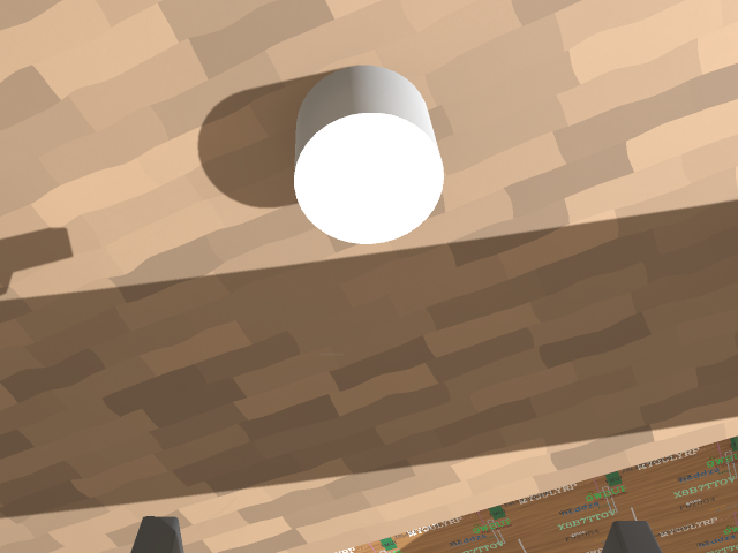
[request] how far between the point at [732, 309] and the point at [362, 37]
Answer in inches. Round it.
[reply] About 6 inches.
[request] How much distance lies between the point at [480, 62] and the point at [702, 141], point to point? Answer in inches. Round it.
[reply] About 3 inches.
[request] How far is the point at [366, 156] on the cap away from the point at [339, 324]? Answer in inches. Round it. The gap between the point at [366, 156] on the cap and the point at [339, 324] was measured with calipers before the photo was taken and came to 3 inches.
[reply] 3 inches.
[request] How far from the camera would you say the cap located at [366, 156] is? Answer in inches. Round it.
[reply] About 7 inches.
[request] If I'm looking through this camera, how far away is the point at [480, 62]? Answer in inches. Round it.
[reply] About 7 inches.
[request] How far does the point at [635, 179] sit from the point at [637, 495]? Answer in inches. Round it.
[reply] About 55 inches.
